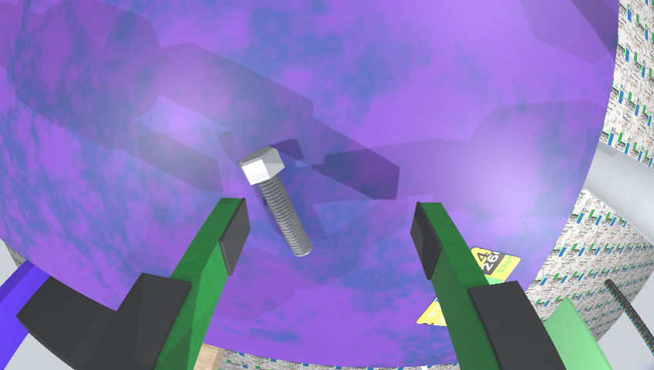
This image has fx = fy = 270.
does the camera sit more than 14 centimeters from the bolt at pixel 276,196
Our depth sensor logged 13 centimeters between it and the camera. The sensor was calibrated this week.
nope

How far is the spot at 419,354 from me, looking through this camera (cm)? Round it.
The camera is 22 centimeters from the spot at 419,354.

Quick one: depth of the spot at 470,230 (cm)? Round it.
15 centimeters from the camera.

